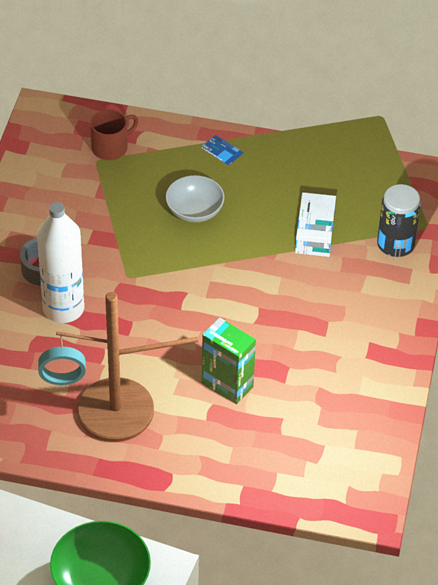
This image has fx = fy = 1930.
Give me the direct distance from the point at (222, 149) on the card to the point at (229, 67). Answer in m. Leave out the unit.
1.51
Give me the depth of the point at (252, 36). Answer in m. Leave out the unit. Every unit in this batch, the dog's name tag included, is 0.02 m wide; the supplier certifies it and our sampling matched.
5.97
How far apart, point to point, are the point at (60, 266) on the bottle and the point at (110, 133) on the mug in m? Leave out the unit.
0.59
